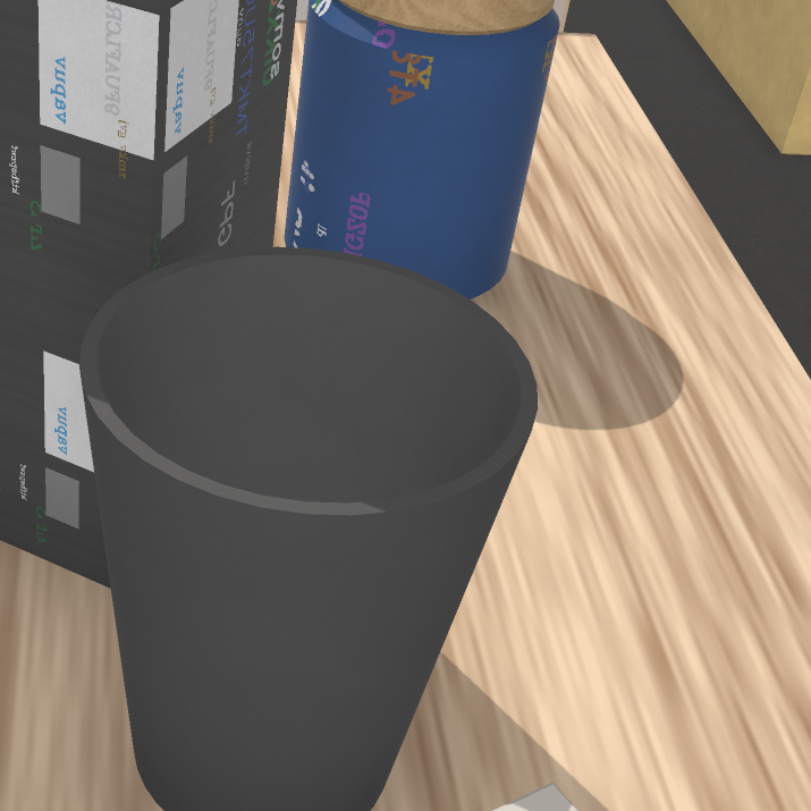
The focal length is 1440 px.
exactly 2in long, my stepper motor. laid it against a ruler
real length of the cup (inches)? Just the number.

4.7

